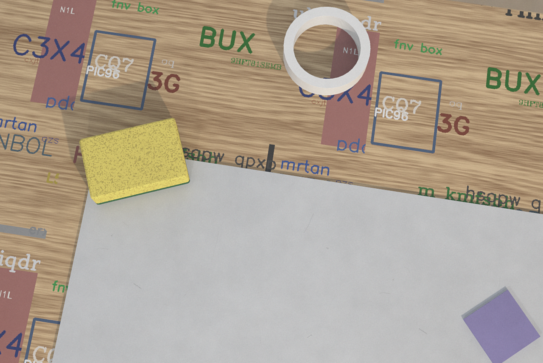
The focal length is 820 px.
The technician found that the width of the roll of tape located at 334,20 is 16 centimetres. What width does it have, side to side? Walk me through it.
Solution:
Physical span = 16.0 cm (given)
There's nothing to calculate: the width is 16.0 cm.
